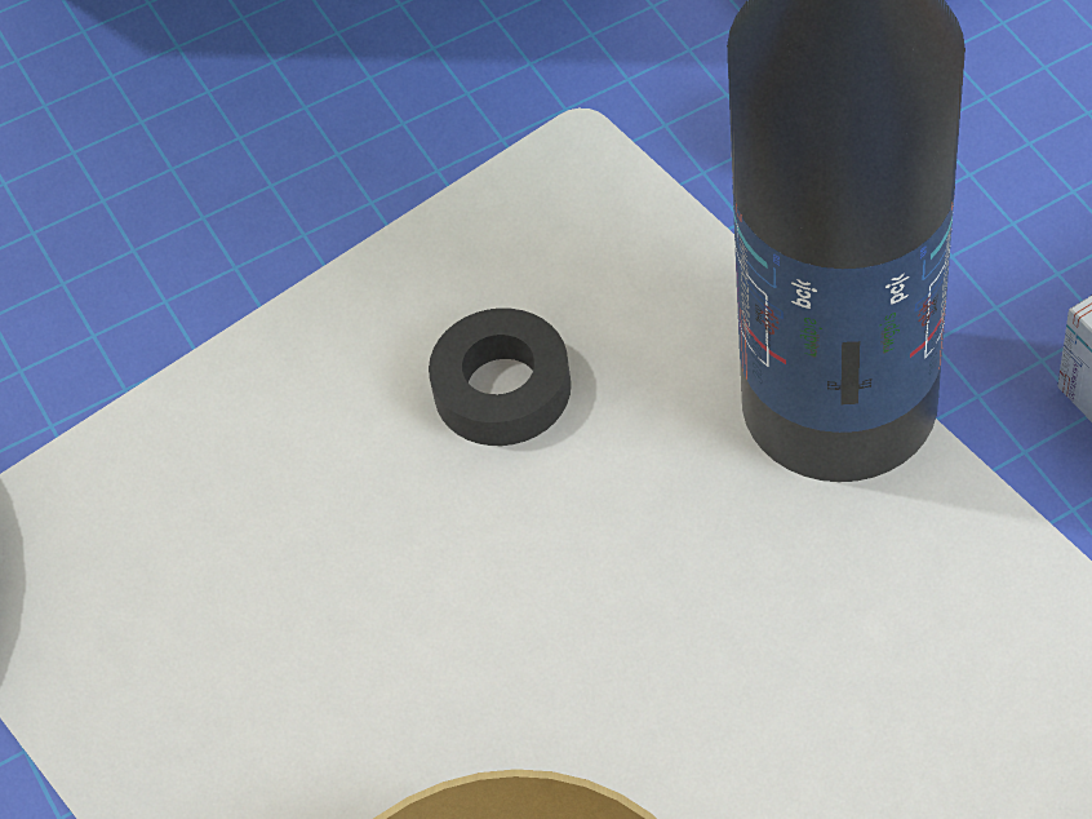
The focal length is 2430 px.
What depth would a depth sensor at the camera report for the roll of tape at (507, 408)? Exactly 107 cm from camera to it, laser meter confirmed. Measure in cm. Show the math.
Depth = 107.0 cm (as stated)
No estimate is needed, so the answer is 107.0 cm.
